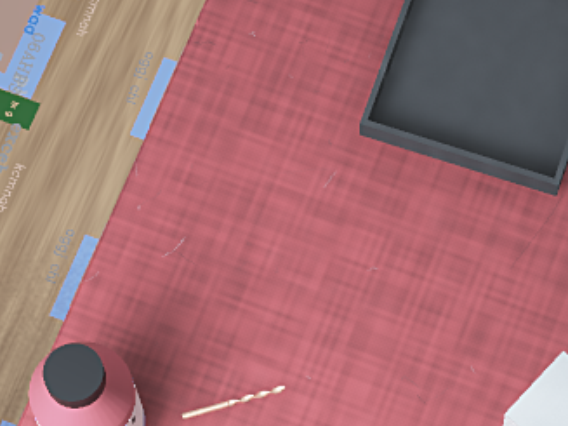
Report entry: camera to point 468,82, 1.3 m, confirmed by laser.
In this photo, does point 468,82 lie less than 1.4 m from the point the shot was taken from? Yes.
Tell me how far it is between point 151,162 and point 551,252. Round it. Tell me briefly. It comes to 0.2 m.
